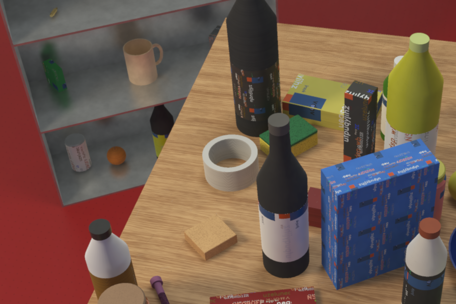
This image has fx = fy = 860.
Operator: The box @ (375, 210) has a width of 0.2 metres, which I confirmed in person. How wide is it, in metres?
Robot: 0.2 metres
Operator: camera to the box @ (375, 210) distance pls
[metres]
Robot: about 1.4 metres
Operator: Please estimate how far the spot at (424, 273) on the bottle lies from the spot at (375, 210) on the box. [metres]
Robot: about 0.13 metres
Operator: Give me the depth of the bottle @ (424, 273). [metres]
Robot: about 1.36 metres
